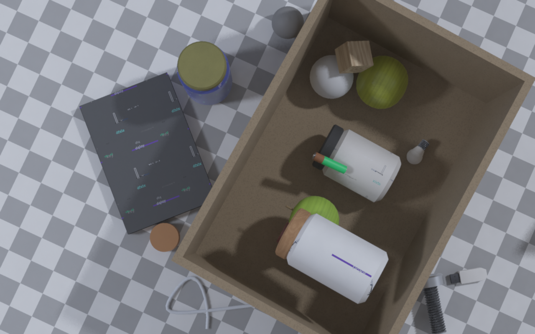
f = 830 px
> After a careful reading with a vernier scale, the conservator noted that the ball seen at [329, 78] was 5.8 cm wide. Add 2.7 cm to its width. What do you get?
8.5 cm
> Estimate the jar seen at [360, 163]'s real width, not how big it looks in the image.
6.9 cm
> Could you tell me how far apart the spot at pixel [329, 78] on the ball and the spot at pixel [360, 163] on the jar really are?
12.1 cm
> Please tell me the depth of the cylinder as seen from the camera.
113.5 cm
